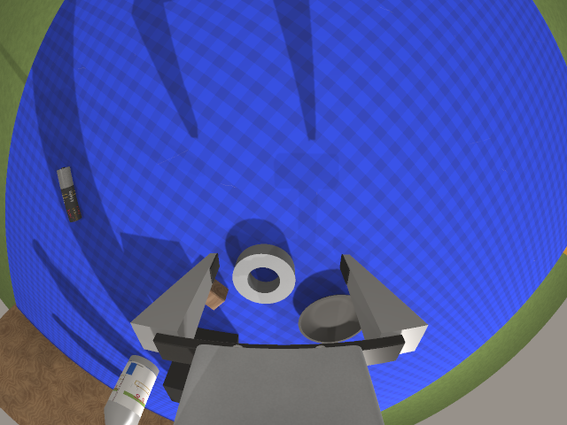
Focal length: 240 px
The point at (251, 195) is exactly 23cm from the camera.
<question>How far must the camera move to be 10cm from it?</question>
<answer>13cm</answer>
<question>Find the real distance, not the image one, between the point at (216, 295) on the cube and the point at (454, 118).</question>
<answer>32.4cm</answer>
